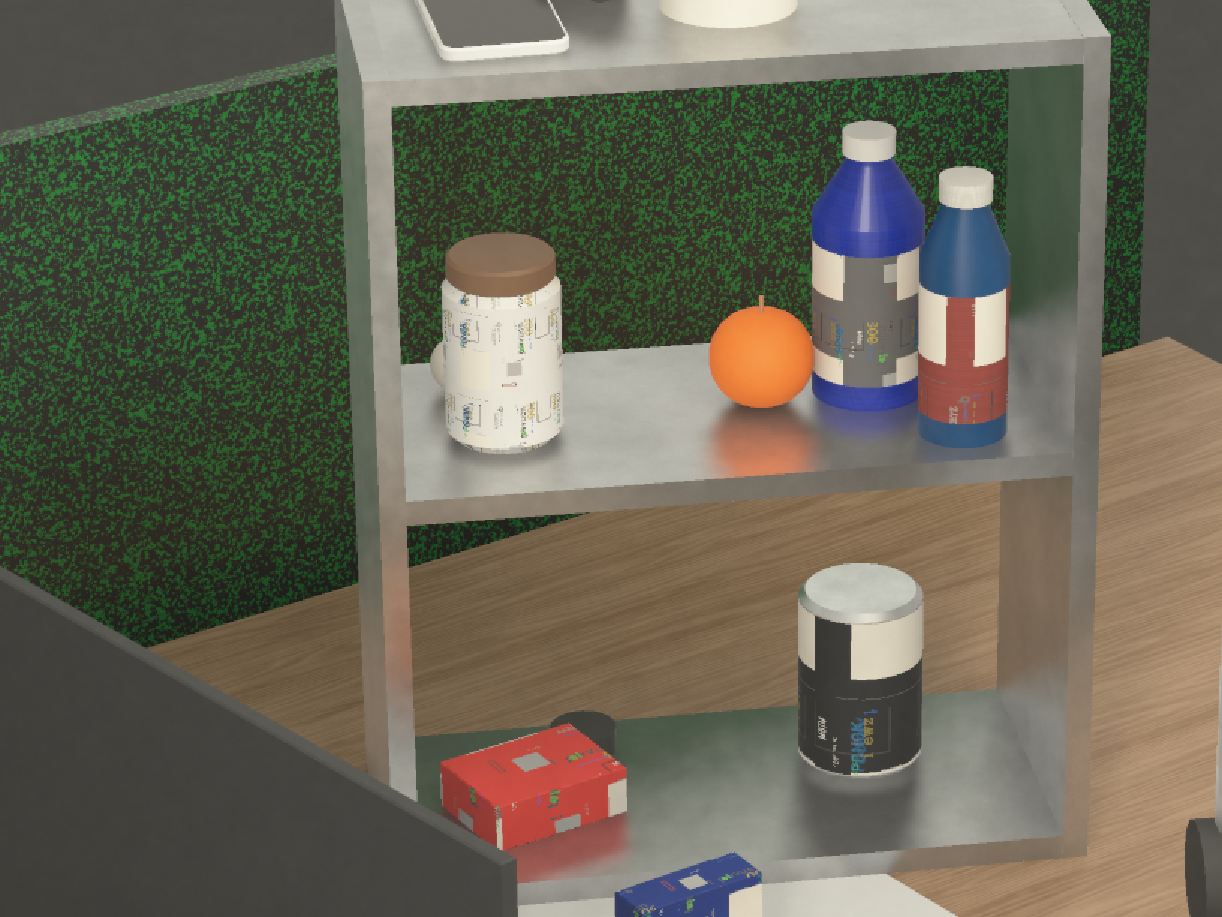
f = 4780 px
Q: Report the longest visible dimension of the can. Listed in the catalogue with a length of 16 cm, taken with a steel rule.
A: 16 cm
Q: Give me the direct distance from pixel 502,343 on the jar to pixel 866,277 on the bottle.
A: 27 cm
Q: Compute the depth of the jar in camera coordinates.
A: 333 cm
